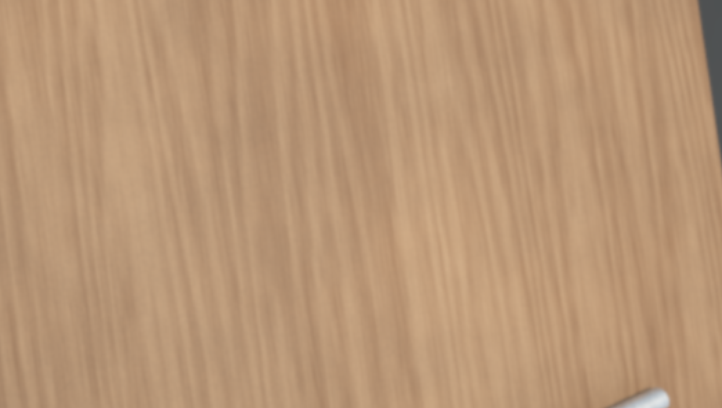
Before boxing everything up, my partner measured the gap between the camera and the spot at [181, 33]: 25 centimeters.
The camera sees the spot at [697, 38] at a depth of 31.5 centimeters.
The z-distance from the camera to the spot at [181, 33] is 25 centimeters.
